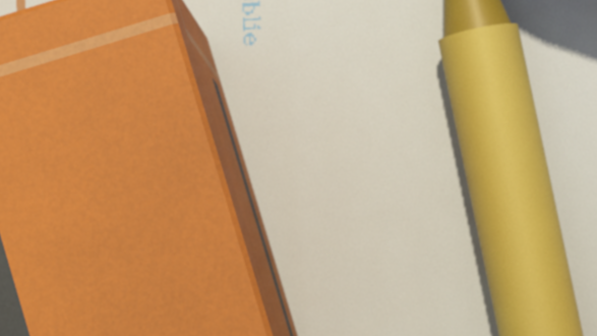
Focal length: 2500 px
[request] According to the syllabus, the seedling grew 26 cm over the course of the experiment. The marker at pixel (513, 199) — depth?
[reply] 43 cm
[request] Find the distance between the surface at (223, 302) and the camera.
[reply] 36.3 cm
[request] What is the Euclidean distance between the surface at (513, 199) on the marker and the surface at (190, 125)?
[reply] 8.4 cm
